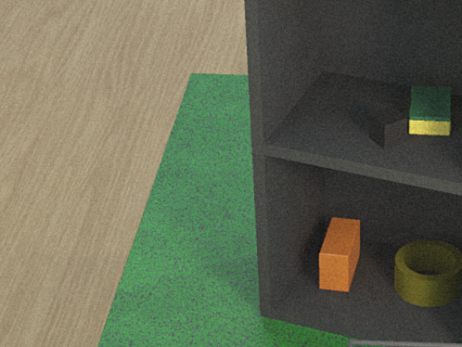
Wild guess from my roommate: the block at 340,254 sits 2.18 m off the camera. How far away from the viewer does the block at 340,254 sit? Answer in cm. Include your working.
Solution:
True size ≈ 11.1 cm
Edge pixels: (335, 289), (343, 218)
Size in pixels = √((343 - 335)² + (289 - 218)²) = 71 px
Focal length ≈ 1400 px
Depth = focal length × true size / size in pixels = 1400 × 11.1 / 71 = 218.9 cm
